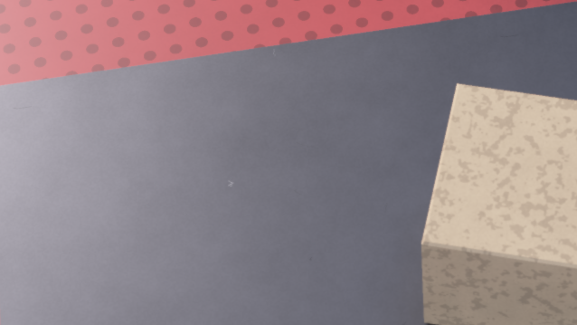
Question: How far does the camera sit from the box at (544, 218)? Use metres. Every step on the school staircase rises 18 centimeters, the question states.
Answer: 0.54 m.

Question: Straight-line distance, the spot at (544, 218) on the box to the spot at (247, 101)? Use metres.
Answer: 0.132 m.

